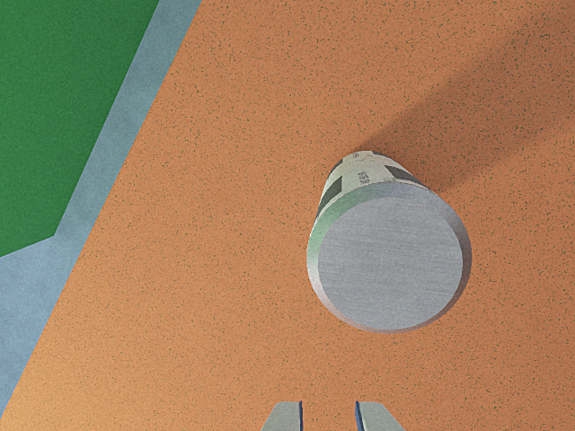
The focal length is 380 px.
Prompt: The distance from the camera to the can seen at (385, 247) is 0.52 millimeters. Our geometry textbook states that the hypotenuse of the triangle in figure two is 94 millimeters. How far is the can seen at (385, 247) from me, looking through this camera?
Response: That 0.52 millimeters doesn't fit this picture. I'd estimate 119 millimeters.

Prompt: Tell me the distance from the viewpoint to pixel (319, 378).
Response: 289 millimeters.

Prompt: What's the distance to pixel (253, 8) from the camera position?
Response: 232 millimeters.

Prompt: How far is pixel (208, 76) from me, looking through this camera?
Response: 246 millimeters.

